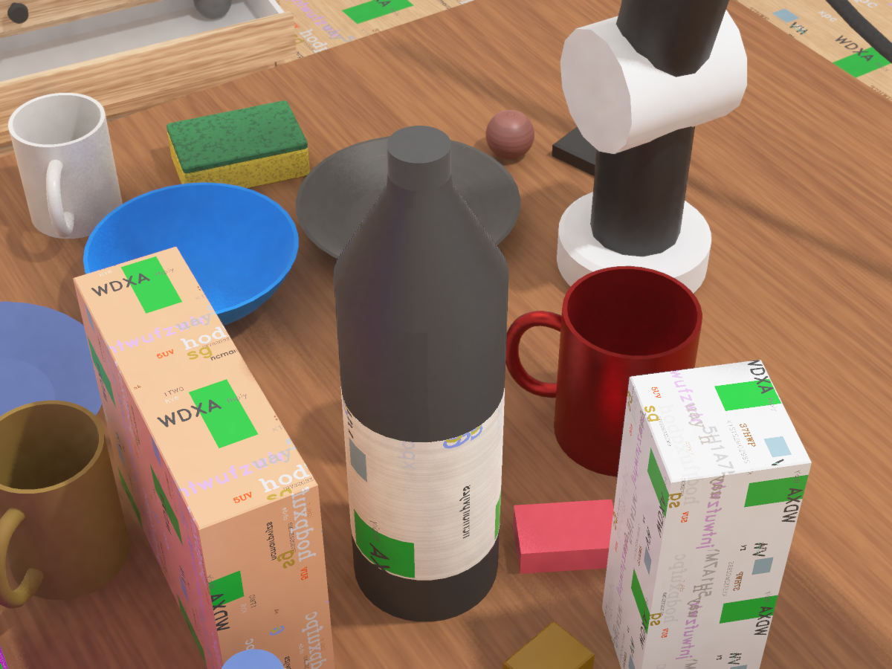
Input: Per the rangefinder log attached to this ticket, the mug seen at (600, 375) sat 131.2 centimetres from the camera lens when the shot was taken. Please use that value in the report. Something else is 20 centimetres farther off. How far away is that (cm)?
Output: 151.2
